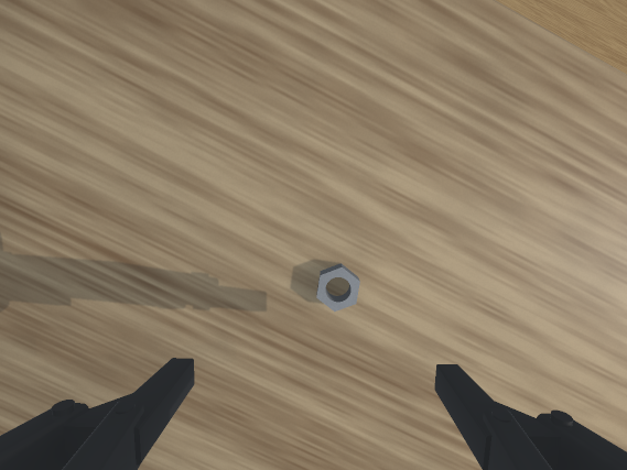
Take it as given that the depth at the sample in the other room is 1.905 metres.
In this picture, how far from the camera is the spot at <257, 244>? 0.164 metres.
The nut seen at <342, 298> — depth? 0.159 metres.
